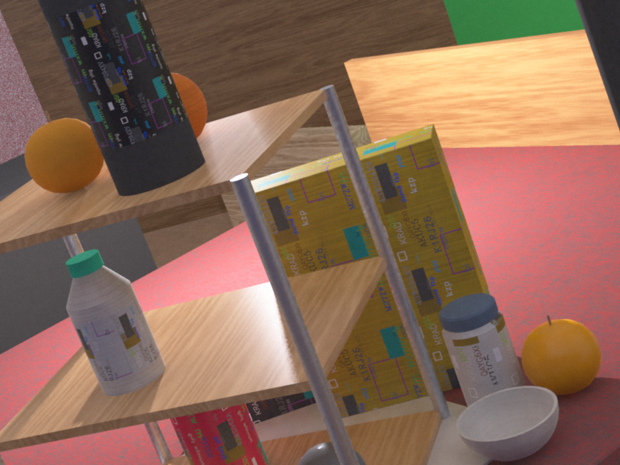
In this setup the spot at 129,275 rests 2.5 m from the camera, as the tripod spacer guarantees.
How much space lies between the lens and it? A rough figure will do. 2.5 m.
